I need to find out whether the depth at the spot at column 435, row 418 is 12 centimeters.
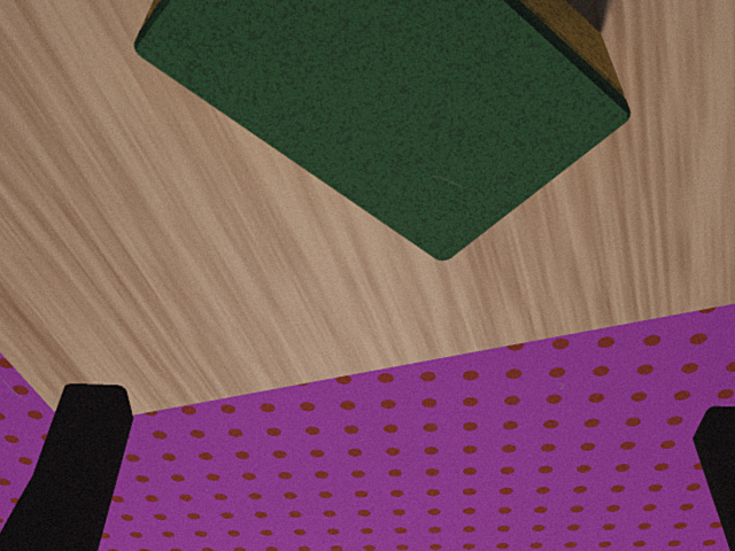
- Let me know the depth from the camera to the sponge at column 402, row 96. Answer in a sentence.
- The distance from the camera to the sponge at column 402, row 96 is 18.6 centimeters.
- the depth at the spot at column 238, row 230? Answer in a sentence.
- Seen from the camera, the spot at column 238, row 230 lies at a depth of 26.3 centimeters.
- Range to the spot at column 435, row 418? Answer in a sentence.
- The scene depth at the spot at column 435, row 418 is 32.9 centimeters.
